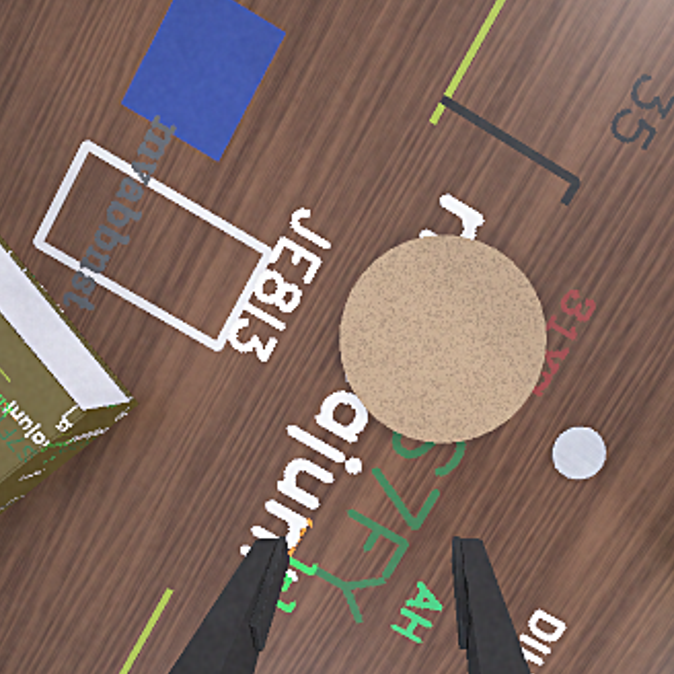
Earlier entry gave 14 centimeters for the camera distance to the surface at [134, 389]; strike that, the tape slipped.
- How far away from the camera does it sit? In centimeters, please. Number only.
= 24
